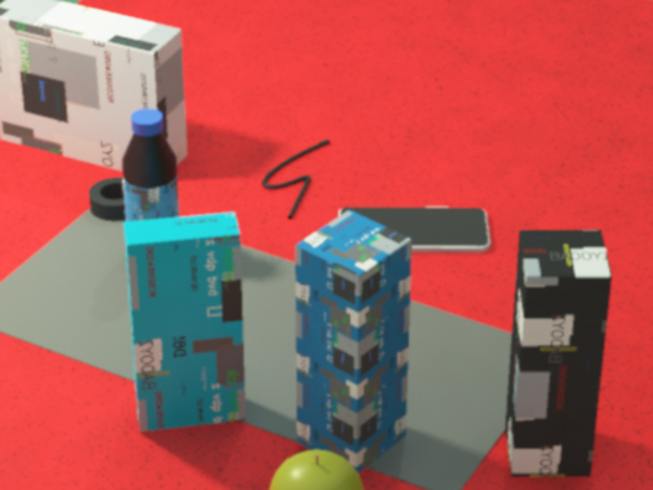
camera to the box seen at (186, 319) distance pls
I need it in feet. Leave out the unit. 5.2
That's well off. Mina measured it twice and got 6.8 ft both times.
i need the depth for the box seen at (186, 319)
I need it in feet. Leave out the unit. 6.8
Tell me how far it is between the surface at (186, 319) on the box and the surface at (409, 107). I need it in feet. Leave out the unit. 2.6
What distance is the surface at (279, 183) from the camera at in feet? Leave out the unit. 8.5
